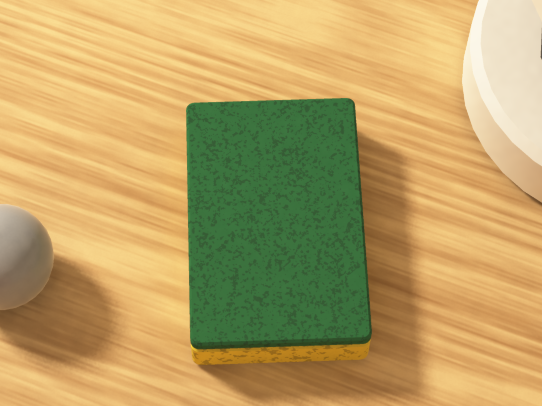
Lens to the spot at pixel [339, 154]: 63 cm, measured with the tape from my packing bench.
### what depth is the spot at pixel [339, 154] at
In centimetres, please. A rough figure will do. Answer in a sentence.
The stated value is 63 cm.

